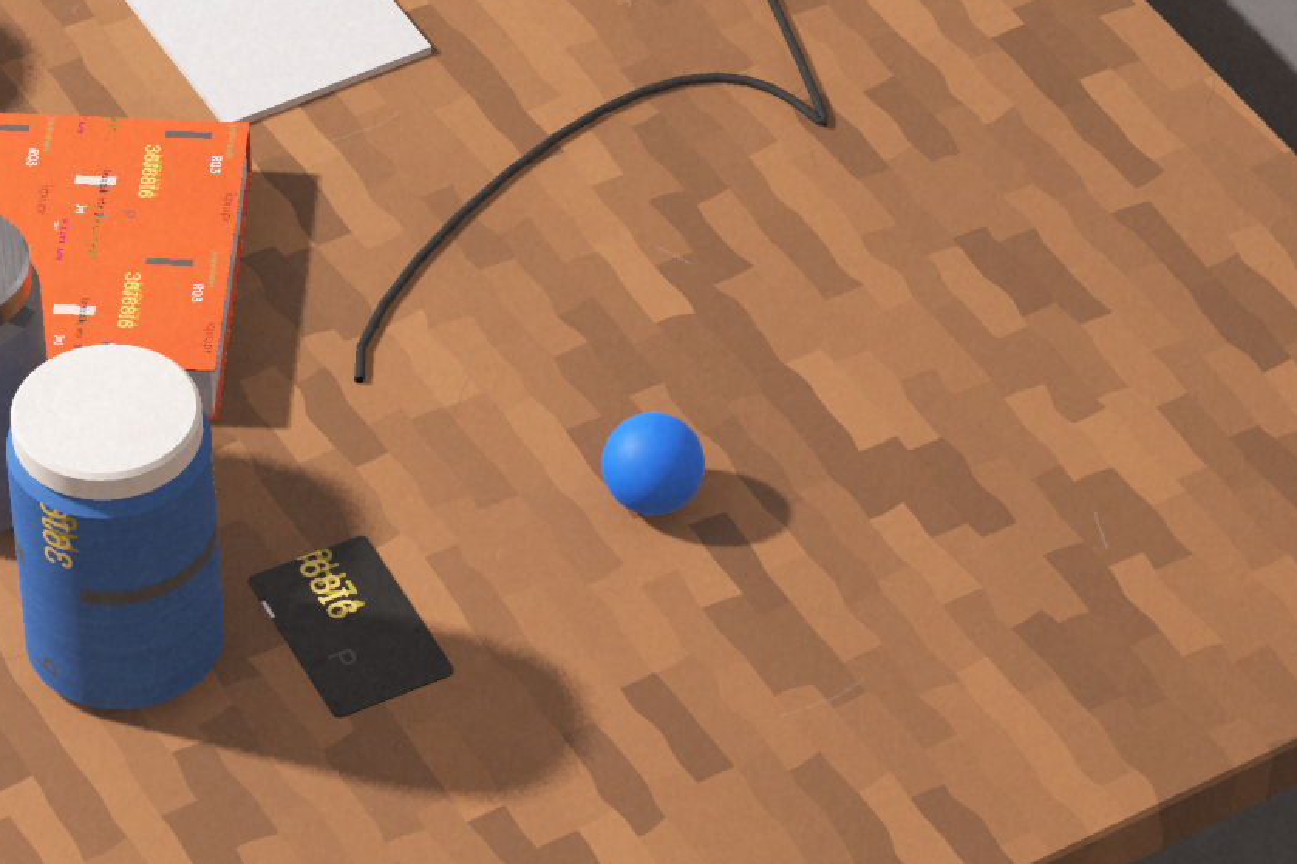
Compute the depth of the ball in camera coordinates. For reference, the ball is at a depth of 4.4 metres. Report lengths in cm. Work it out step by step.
Depth ≈ 440.0 cm, as given
No estimate is needed, so the answer is 440.0 cm.
